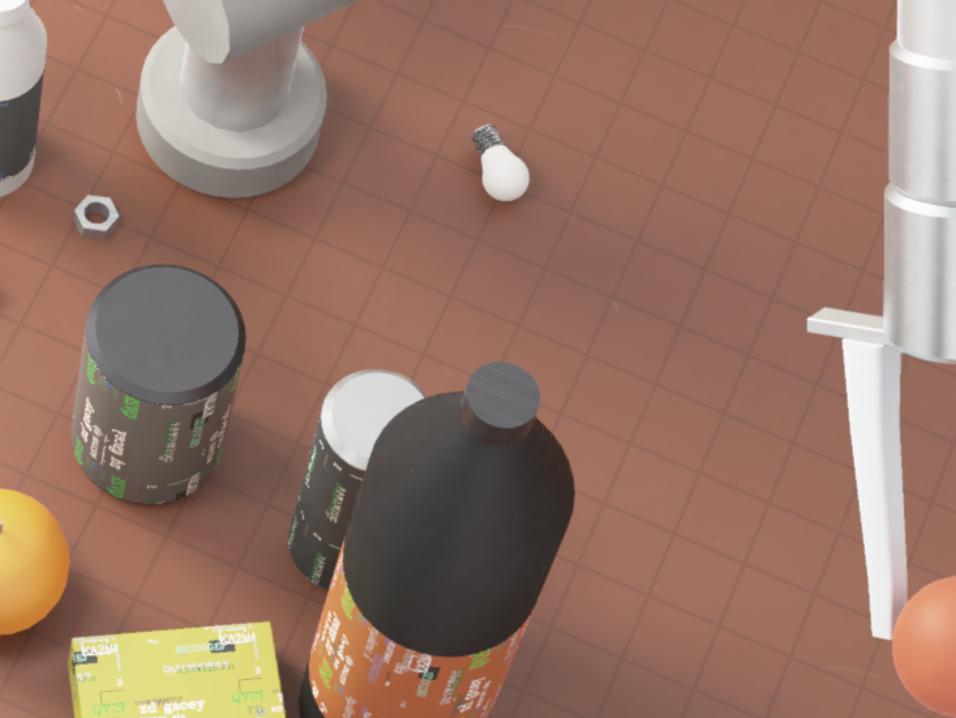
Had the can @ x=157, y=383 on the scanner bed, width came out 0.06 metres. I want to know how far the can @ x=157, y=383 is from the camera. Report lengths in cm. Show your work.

True size ≈ 6.0 cm (your figure)
Endpoints: (80, 373), (233, 395)
Apparent size = √((233 − 80)² + (395 − 373)²) = 155 px
Focal length ≈ 3700 px
Distance = focal length × true size / apparent size = 3700 × 6.0 / 155 = 143.2 cm
